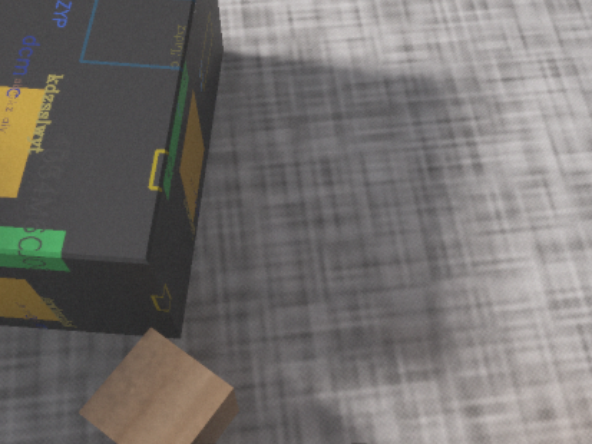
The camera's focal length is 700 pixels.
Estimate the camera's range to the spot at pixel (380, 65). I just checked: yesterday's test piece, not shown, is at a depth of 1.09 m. 0.23 m
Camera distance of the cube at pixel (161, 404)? 0.16 m
